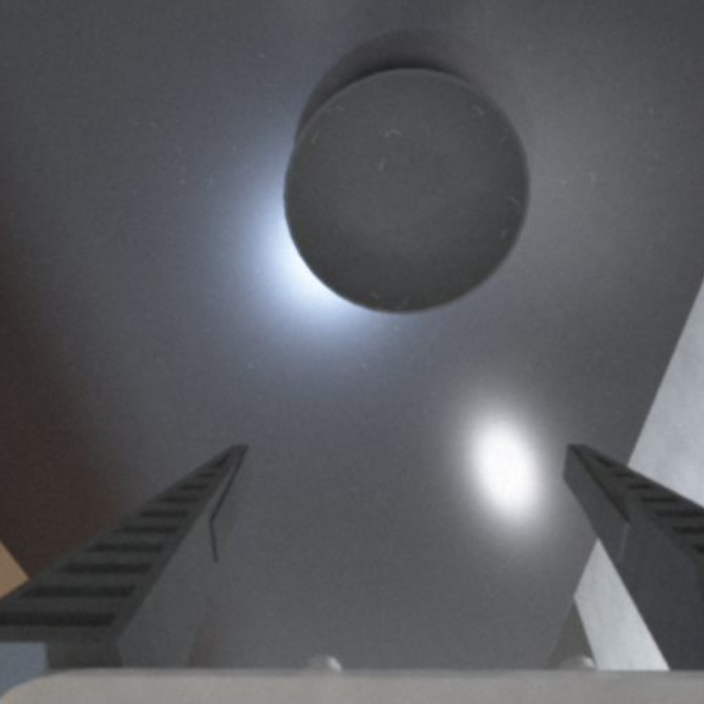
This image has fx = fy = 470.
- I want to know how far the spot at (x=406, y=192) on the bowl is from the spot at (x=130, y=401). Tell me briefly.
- Around 34.6 cm.
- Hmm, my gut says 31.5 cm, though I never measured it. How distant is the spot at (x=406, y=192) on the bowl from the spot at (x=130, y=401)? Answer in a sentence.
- My estimate is 34.6 cm.
